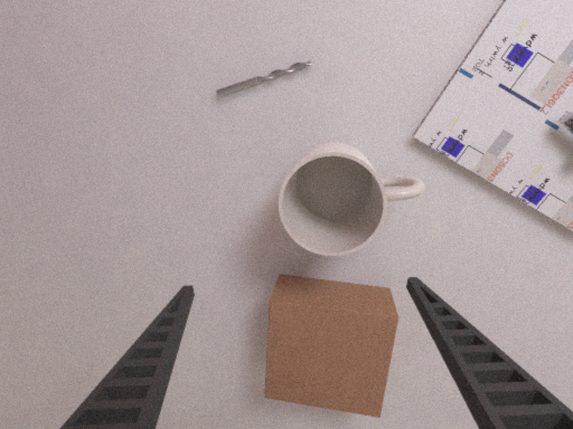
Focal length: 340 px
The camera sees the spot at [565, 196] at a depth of 12.6 in.
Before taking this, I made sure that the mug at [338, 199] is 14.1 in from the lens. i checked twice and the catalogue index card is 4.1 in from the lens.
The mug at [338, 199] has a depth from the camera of 14.1 in.
